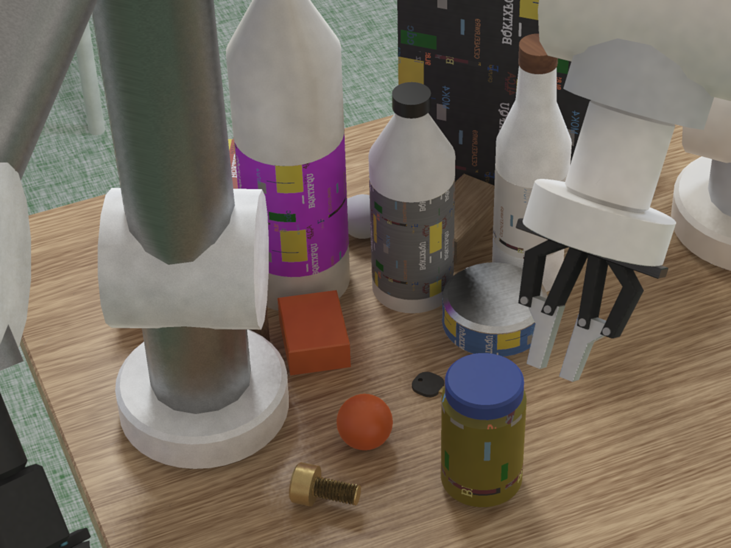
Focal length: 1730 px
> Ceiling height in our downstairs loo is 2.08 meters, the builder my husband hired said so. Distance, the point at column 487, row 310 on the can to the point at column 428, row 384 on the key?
Around 0.08 meters.
